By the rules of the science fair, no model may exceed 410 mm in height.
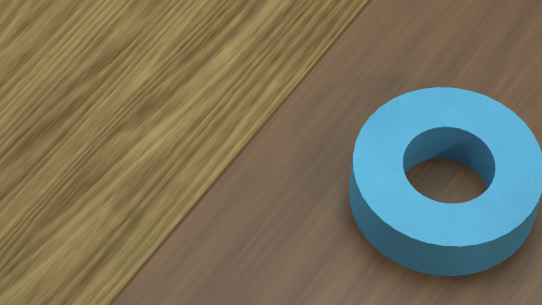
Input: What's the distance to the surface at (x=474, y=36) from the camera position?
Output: 765 mm or so.
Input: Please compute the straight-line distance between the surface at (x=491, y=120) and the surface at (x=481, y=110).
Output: Straight line: 5 mm.
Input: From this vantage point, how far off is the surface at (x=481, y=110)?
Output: That's 721 mm.
